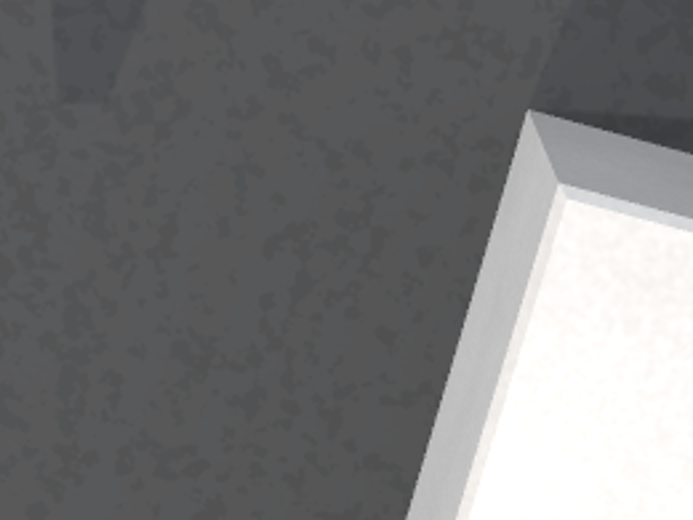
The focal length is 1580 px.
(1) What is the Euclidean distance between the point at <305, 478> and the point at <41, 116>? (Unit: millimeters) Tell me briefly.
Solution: Estimated: 42 millimeters.
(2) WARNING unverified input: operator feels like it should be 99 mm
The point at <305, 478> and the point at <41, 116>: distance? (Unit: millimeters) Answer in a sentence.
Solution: My estimate is 42 millimeters.
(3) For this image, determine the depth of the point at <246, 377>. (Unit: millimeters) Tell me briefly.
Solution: Approximately 150 millimeters.
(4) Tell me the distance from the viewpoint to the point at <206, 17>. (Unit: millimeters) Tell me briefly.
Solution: 142 millimeters, roughly.
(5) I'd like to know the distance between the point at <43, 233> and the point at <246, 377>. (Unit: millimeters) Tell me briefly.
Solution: 23 millimeters
